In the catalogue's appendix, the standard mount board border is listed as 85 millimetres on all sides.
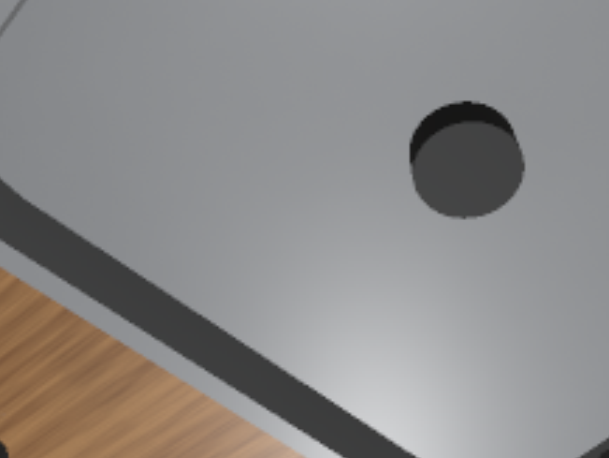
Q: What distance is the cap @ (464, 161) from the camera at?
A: Around 224 millimetres.
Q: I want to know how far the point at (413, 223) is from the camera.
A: Around 249 millimetres.
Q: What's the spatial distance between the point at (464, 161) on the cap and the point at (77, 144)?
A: Around 106 millimetres.
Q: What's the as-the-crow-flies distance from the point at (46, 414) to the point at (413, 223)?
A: Around 147 millimetres.
